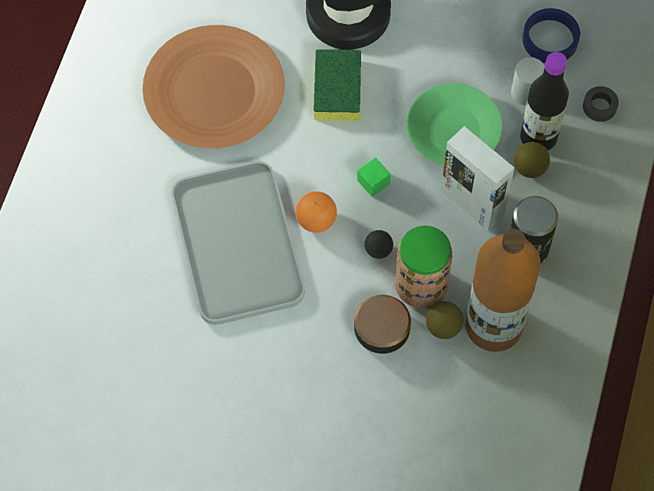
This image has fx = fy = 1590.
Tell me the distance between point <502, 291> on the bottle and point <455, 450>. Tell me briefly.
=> Just about 0.28 m.
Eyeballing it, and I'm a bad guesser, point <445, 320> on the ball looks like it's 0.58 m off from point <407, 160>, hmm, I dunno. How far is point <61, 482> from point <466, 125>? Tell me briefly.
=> Roughly 0.85 m in a straight line.
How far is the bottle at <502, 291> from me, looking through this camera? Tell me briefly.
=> Maybe 2.19 m.
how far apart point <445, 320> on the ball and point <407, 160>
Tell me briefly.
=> Looks like 0.3 m.
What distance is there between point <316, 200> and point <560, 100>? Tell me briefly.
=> 0.4 m or so.
